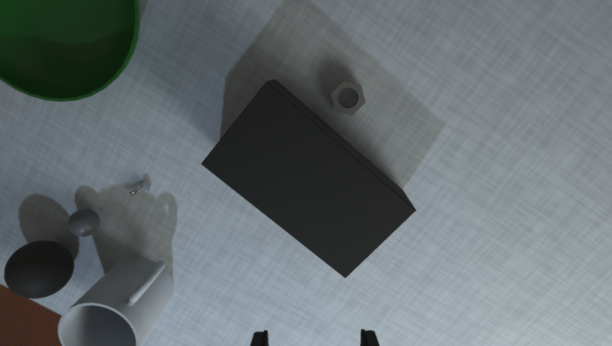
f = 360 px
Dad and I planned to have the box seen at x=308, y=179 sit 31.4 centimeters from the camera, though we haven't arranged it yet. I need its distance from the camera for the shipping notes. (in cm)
34.7 centimeters
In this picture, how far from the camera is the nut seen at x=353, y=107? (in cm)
37.2 centimeters
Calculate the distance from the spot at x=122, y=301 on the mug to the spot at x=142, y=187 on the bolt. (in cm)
12.4 centimeters
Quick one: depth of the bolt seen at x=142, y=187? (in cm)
41.4 centimeters
